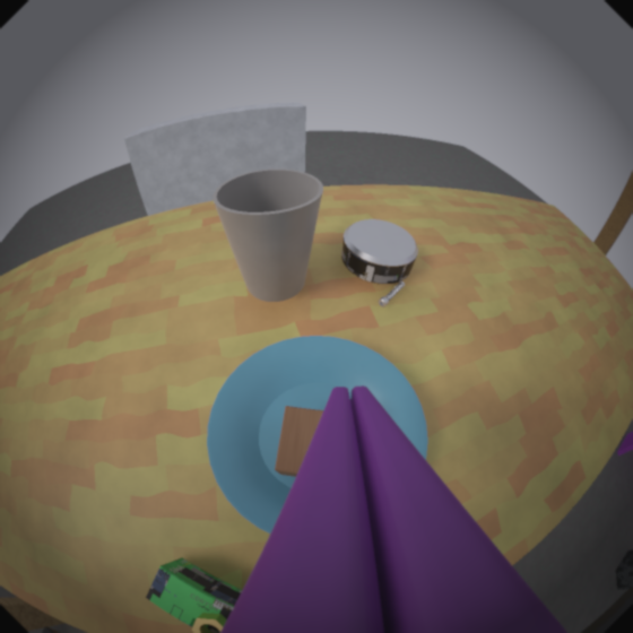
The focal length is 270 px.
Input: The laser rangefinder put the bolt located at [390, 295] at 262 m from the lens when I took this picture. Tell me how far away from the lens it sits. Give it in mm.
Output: I think there's been a mix-up: it looks like 262 mm, not 262 m.
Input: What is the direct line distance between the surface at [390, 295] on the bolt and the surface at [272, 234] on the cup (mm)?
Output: 137 mm
